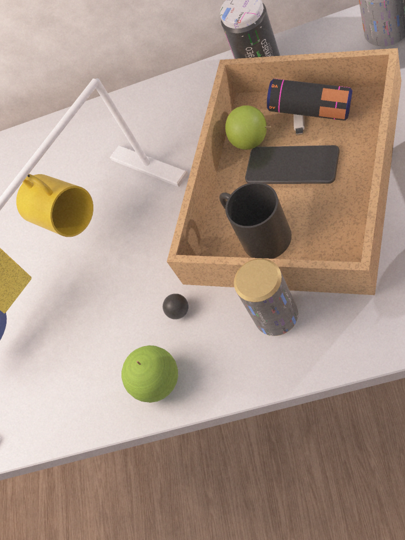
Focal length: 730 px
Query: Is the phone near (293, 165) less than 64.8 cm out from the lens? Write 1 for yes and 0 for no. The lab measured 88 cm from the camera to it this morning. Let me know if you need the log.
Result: 0
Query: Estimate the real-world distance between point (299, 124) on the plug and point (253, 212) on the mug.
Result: roughly 14.2 cm
